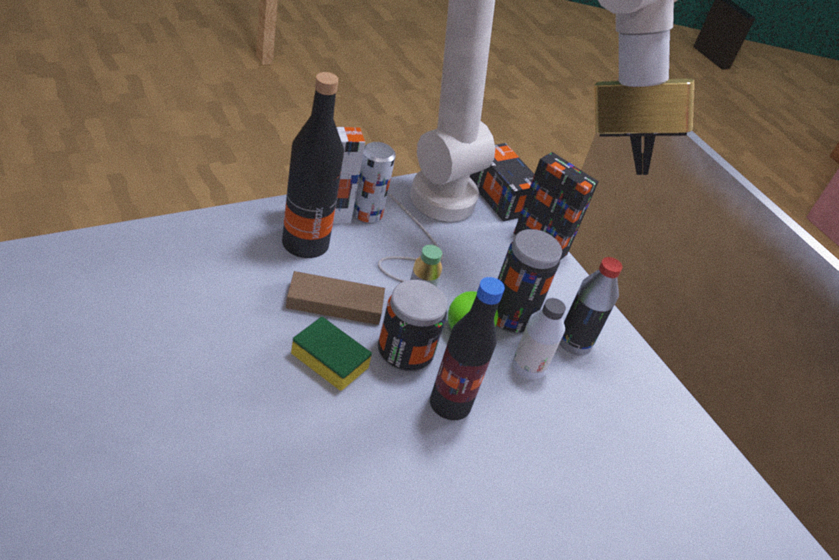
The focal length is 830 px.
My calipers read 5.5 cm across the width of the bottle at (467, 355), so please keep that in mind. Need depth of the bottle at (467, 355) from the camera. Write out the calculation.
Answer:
True span ≈ 5.5 cm (from the question)
Edge pixels: (448, 341), (492, 355)
Span in pixels = sqrt((492 - 448)^2 + (355 - 341)^2) = 46 px
Distance from the camera = focal length * true span / span in pixels = 830 * 5.5 / 46 = 99.2 cm
